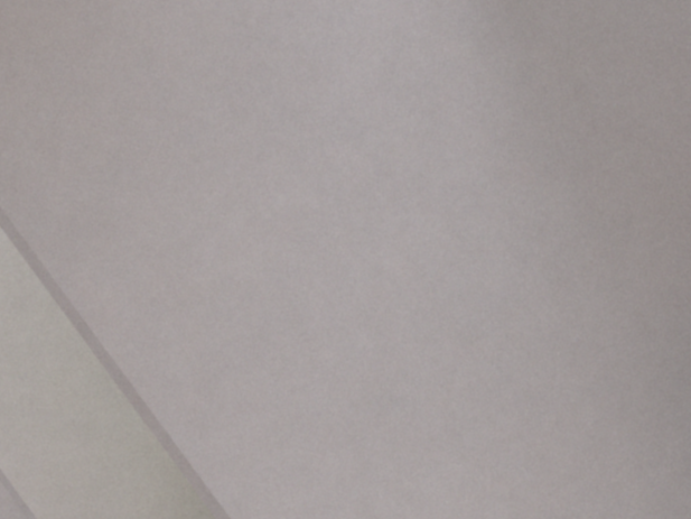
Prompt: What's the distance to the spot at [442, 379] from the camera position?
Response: 51.1 centimeters

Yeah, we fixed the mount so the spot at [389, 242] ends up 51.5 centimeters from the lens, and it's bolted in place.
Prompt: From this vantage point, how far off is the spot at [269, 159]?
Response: 51.7 centimeters

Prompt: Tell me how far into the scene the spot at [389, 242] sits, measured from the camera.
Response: 51.5 centimeters

